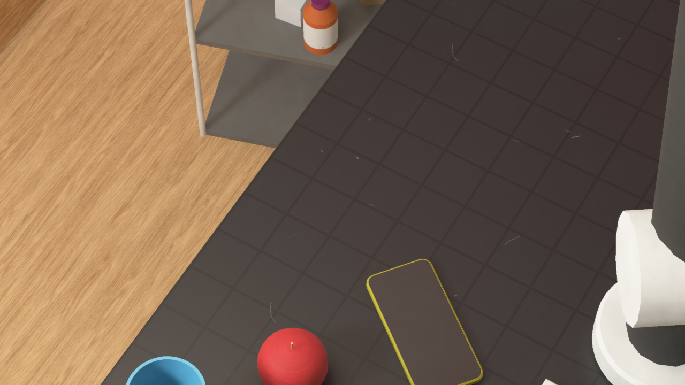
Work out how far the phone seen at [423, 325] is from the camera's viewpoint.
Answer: 1.7 meters.
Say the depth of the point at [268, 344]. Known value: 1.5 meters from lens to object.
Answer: 1.5 meters.
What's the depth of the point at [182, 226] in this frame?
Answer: 2.6 meters.
